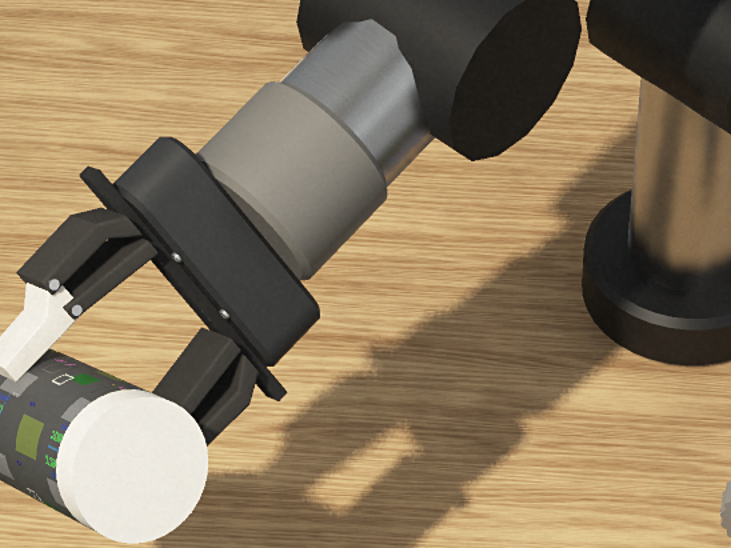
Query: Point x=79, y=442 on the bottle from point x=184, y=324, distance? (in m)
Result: roughly 0.46 metres
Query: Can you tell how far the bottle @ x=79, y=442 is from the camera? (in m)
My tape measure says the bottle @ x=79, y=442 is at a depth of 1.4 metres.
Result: It's 1.4 metres.
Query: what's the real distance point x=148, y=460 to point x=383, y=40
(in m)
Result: I get 0.23 metres.
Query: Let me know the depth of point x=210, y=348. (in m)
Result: The camera is 1.52 metres from point x=210, y=348.
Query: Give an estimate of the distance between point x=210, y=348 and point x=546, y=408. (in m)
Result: Straight line: 0.37 metres.
